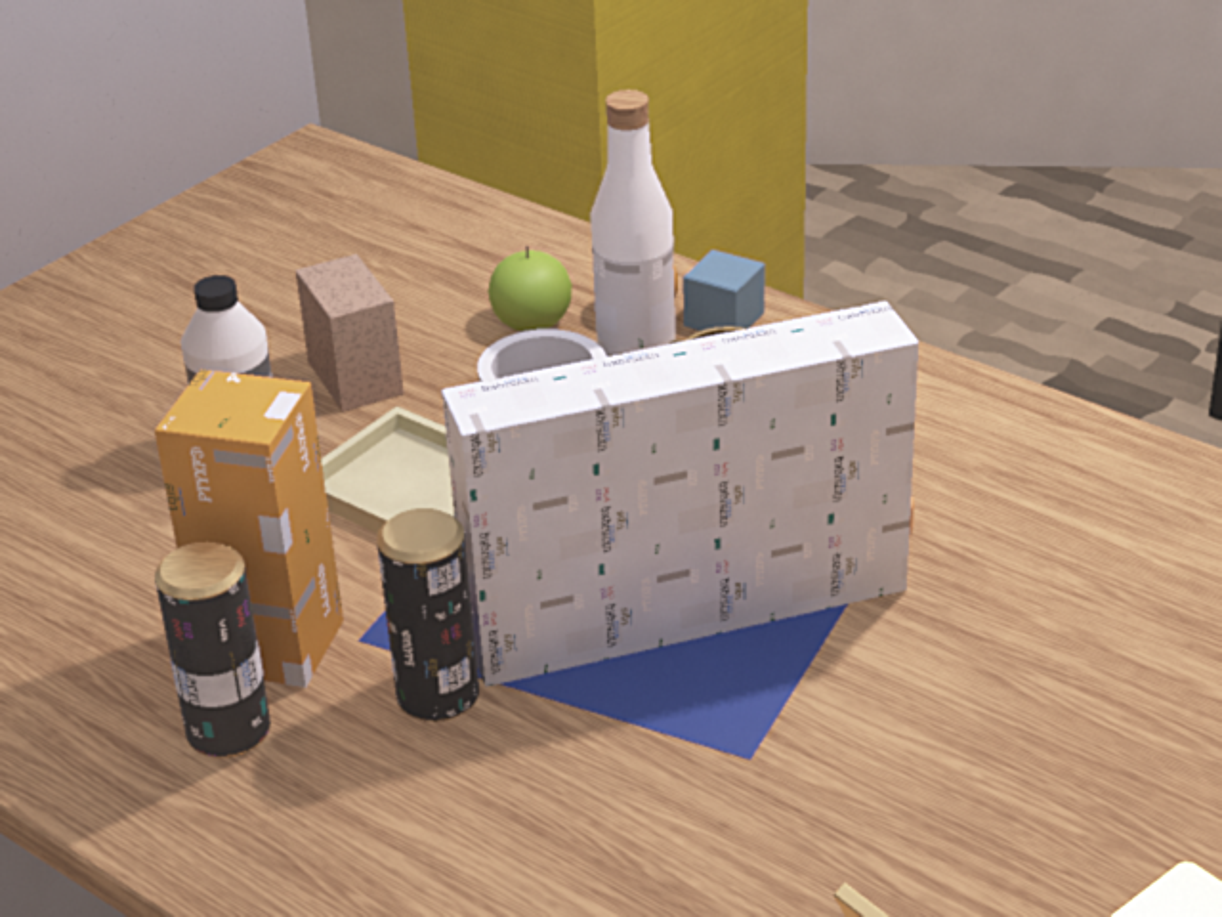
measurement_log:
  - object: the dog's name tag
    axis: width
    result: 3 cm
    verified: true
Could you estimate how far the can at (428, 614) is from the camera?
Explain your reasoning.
Actual size ≈ 5.2 cm
Opposite edges: (386, 619), (471, 610)
Apparent size = √((471 − 386)² + (619 − 610)²) = 85 px
Focal length ≈ 2230 px
Distance from the camera = focal length × actual size / apparent size = 2230 × 5.2 / 85 = 136.4 cm
